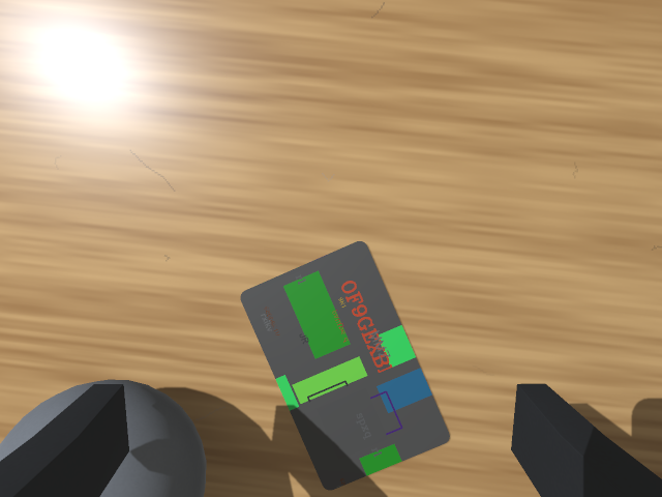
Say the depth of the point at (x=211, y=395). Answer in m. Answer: 0.188
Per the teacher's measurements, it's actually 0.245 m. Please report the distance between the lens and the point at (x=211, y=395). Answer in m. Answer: 0.245
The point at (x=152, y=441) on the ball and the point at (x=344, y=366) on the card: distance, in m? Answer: 0.097
